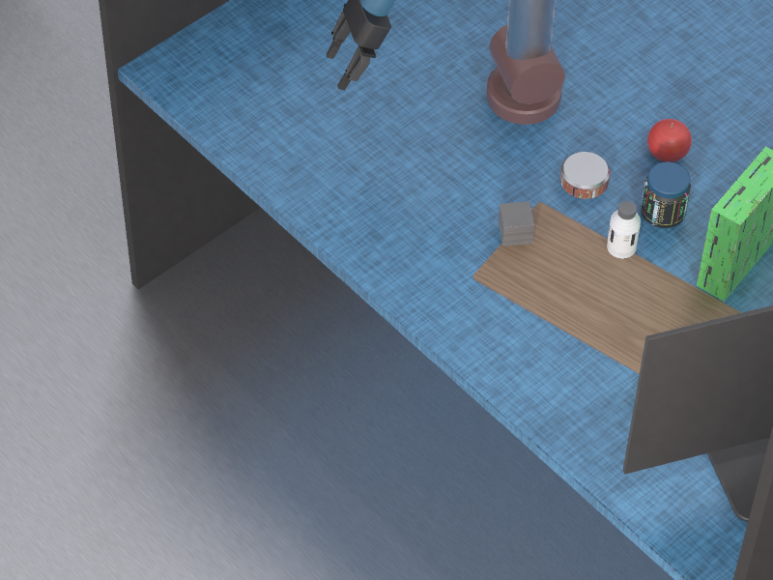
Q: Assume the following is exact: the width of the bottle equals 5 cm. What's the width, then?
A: 5 cm
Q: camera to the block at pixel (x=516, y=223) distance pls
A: ~408 cm
